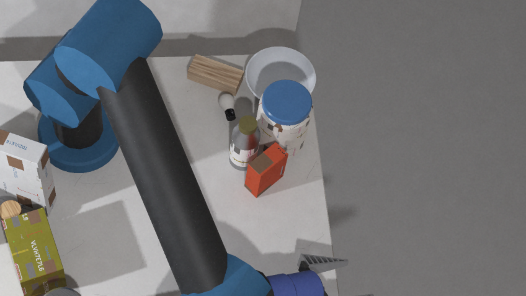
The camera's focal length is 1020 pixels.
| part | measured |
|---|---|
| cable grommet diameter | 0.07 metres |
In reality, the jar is 0.09 metres wide.
